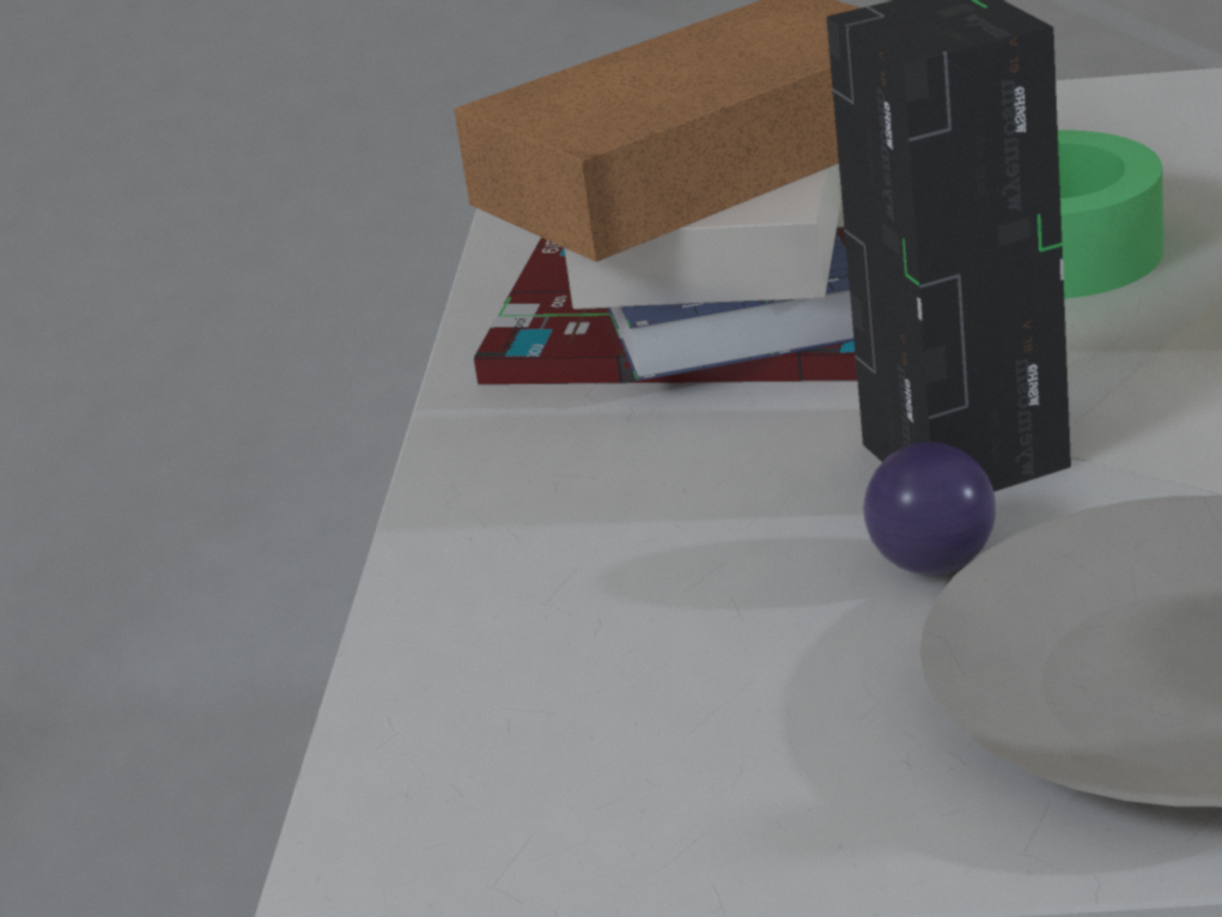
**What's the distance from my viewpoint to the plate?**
about 1011 millimetres

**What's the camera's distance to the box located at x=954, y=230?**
about 1075 millimetres

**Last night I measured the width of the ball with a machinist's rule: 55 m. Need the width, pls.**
About 55 millimetres, going by the photo. Is 55 m a typo?

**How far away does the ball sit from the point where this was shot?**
about 1051 millimetres

